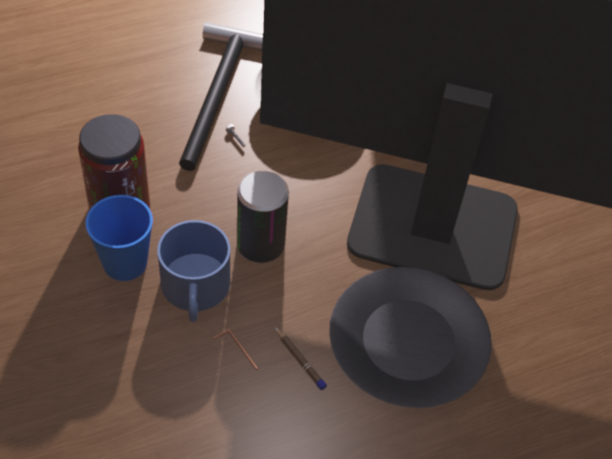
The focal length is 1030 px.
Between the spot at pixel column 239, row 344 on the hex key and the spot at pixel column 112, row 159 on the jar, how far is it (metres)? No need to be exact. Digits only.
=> 0.3
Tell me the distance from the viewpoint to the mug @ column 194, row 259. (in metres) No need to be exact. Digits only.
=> 1.4
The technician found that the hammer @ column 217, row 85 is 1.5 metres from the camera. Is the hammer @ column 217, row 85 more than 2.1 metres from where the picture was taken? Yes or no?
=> No
